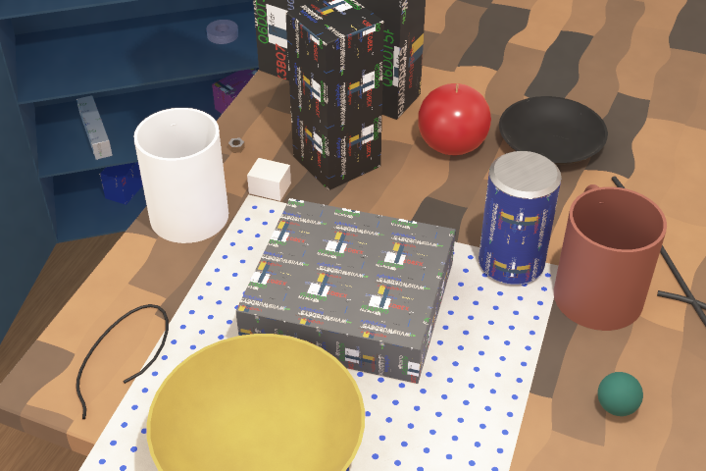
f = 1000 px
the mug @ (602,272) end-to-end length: 13.4 centimetres.
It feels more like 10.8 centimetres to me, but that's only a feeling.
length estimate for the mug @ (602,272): 13.4 centimetres.
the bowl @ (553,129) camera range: 115.9 centimetres.
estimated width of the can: 6.2 centimetres.
